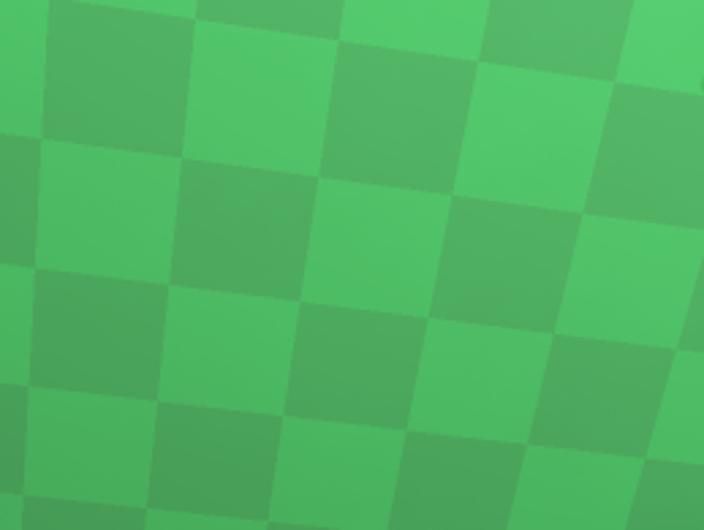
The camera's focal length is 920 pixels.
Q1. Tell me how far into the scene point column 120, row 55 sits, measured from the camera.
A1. roughly 0.303 m

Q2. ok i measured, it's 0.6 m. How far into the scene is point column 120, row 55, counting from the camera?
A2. 0.6 m

